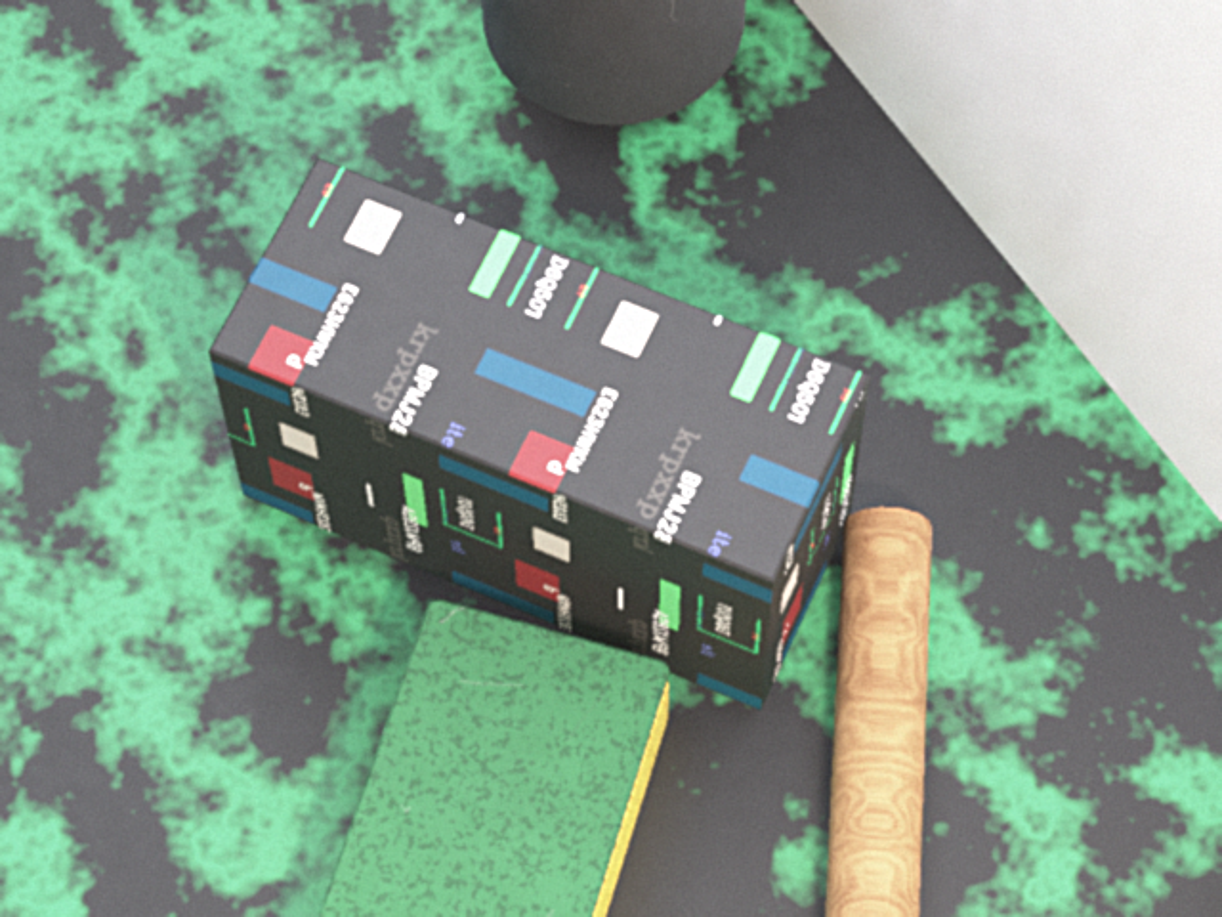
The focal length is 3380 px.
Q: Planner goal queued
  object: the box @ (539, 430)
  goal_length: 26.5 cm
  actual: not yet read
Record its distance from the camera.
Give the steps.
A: Real size ≈ 18.1 cm
Endpoints: (237, 302), (833, 550)
Apparent size = √((833 − 237)² + (550 − 302)²) = 646 px
Depth = focal length × real size ÷ apparent size = 3380 × 18.1 ÷ 646 = 94.7 cm
